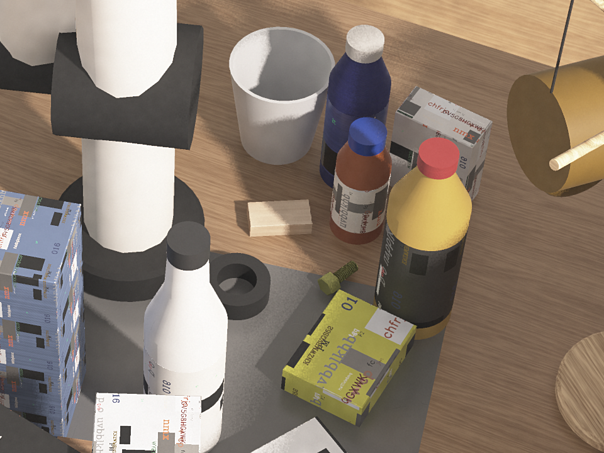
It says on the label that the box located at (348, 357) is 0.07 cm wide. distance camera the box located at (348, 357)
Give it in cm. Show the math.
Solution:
0.07 cm can't be right, so I'll go by the picture.
Physical size: about 7.3 cm
Edges: (309, 331), (388, 383)
Size in the image = sqrt((388 - 309)^2 + (383 - 331)^2) = 95 px
Focal length: about 2060 px
Distance = focal length * physical size / size in the image = 2060 * 7.3 / 95 = 158.3 cm
